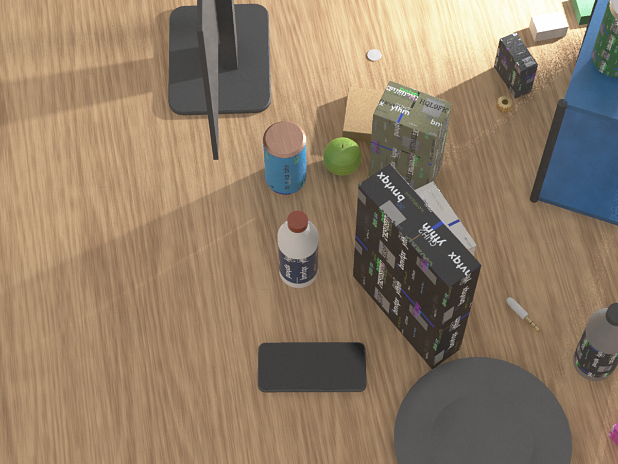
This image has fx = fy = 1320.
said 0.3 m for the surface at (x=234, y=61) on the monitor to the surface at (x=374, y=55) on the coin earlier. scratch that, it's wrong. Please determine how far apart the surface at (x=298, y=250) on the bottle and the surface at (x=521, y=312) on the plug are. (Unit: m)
0.36 m
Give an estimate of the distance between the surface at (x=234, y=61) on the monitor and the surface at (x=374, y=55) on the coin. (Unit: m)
0.24 m
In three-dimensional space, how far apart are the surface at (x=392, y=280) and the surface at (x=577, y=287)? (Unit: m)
0.32 m
